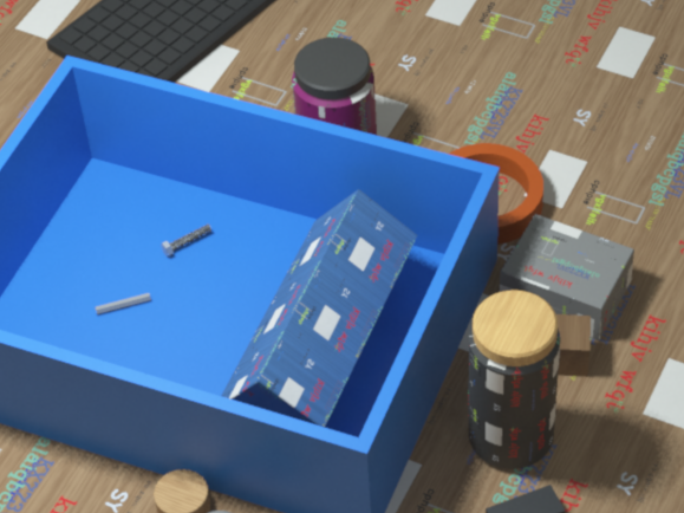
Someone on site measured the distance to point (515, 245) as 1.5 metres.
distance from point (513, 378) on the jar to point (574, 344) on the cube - 0.13 metres
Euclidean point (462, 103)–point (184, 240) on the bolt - 0.28 metres
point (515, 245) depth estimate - 1.5 metres
